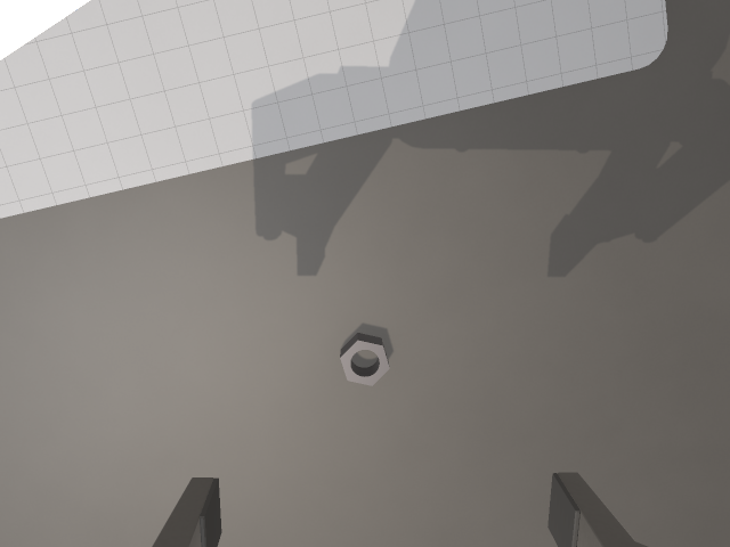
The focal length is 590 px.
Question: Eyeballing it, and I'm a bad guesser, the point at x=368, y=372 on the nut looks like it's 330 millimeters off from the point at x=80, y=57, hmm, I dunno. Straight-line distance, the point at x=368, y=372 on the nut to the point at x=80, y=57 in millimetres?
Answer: I get 145 millimeters.

